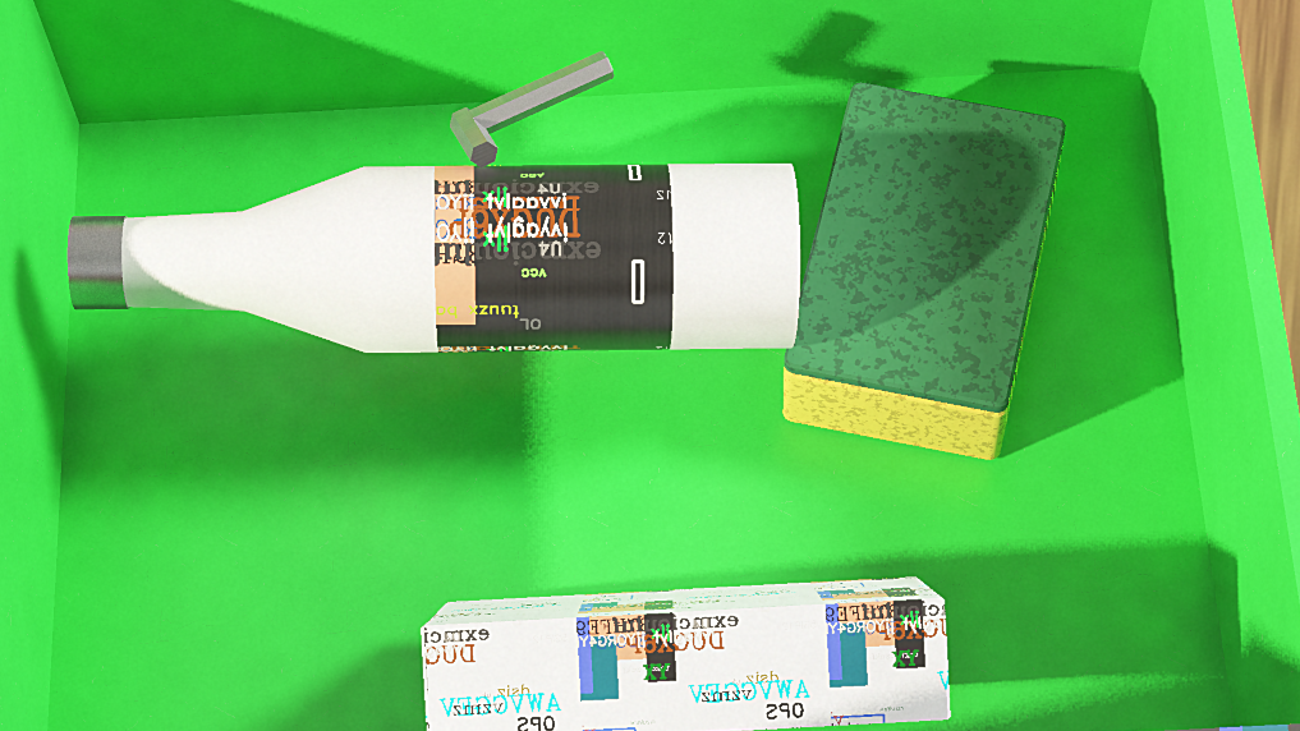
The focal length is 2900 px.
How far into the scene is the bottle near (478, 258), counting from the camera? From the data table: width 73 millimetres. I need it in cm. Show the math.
True span ≈ 7.3 cm (given)
Edge pixels: (433, 167), (434, 352)
Span in the image = √((434 - 433)² + (352 - 167)²) = 185 px
Depth = focal length × true span / span in the image = 2900 × 7.3 / 185 = 114.4 cm
